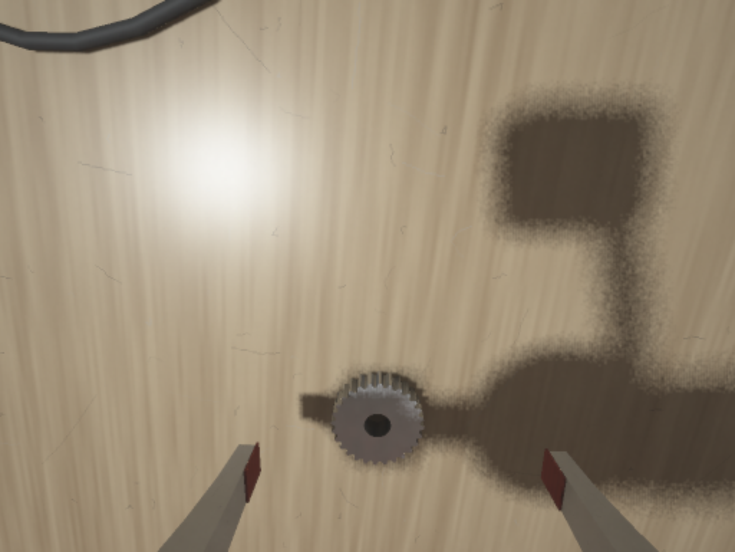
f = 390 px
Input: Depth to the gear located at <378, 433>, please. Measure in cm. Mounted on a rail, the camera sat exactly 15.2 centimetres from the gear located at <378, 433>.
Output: The answer is 15.2 centimetres.
